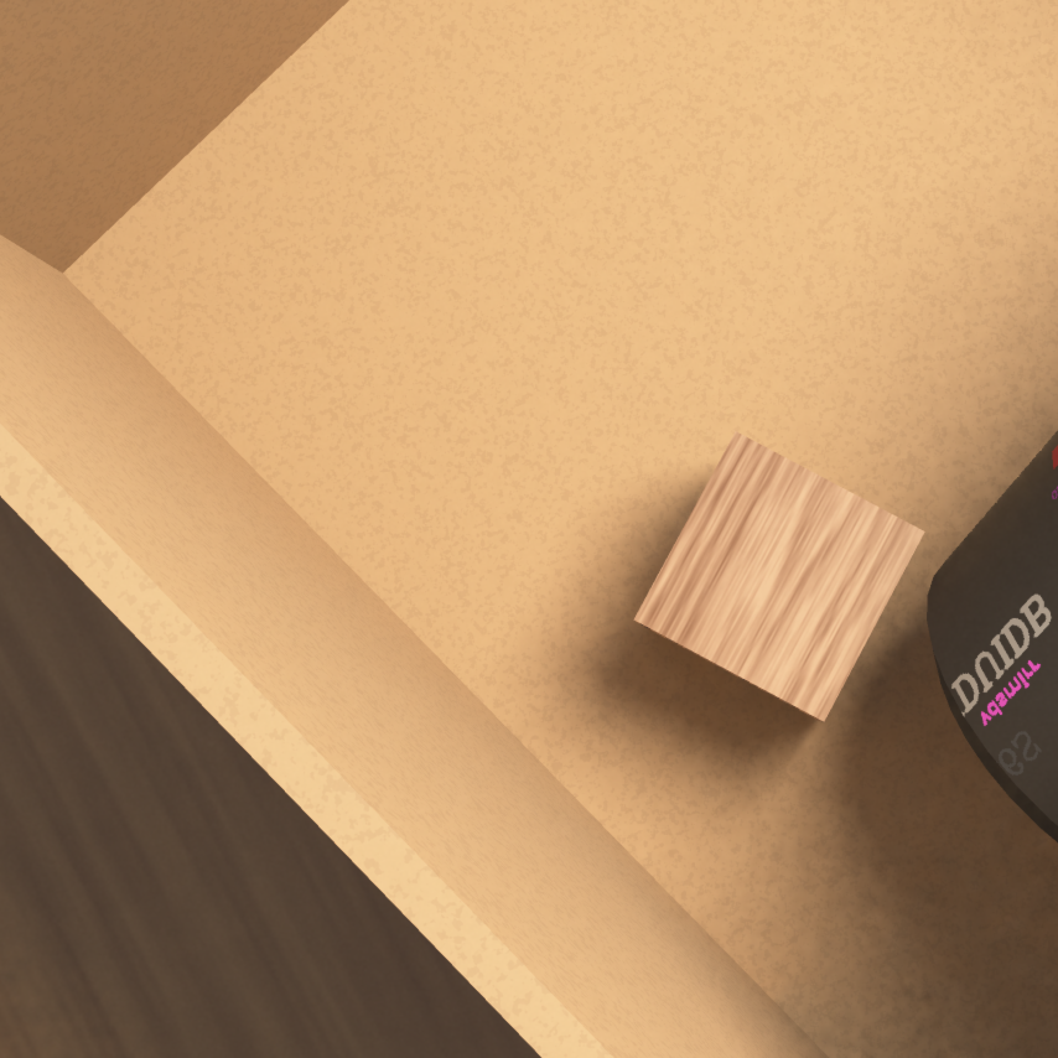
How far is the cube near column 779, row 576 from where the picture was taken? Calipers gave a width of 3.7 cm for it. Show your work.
Real size ~ 3.7 cm (from the question)
Edges: (683, 525), (874, 627)
Apparent size = sqrt((874 - 683)**2 + (627 - 525)**2) = 217 px
Focal length ~ 2010 px
Distance from the camera = focal length * real size / apparent size = 2010 * 3.7 / 217 = 34.3 cm
